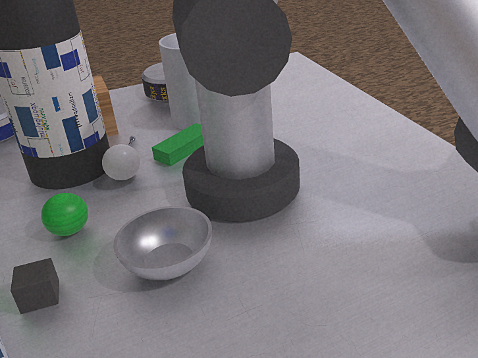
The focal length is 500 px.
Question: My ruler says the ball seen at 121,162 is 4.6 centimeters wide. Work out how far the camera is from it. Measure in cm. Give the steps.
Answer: Actual span ≈ 4.6 cm (as stated)
Edge pixels: (102, 162), (139, 162)
Apparent span = 139 - 102 = 37 px
Distance = focal length · actual span / apparent span = 500 · 4.6 / 37 = 62.2 cm
